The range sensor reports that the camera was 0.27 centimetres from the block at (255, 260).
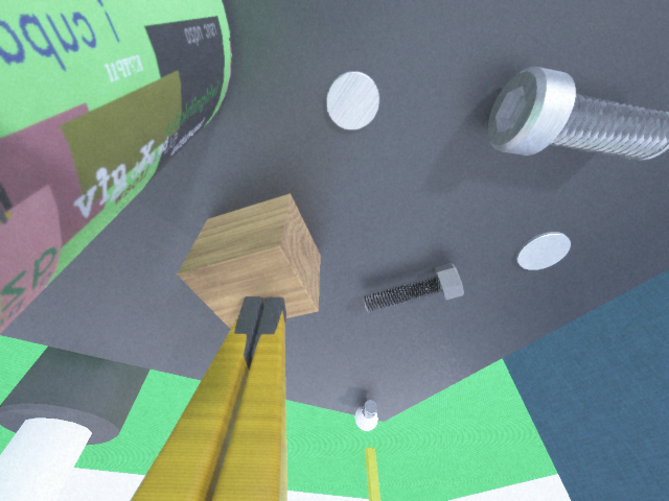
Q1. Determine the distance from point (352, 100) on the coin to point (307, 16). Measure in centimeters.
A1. approx. 2.7 centimetres

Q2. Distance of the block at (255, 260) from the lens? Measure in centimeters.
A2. About 10.2 centimetres, going by the photo. Is 0.27 centimetres a typo?

